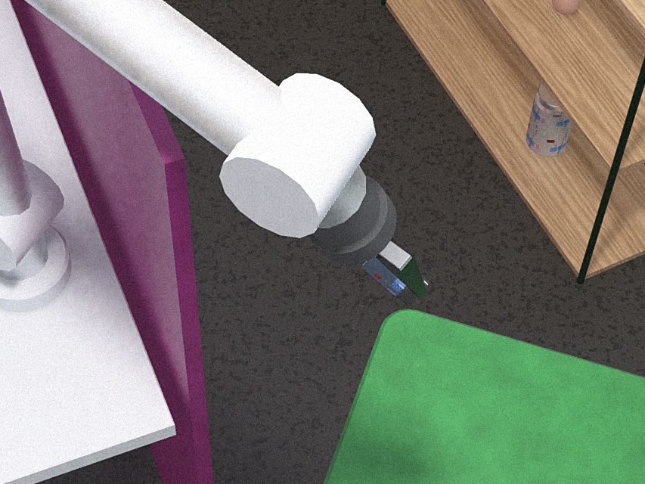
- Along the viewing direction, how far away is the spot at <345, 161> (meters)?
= 1.22
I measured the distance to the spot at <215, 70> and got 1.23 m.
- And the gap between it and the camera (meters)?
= 1.23
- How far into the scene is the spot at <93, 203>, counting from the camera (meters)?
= 2.1
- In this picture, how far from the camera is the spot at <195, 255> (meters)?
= 2.68
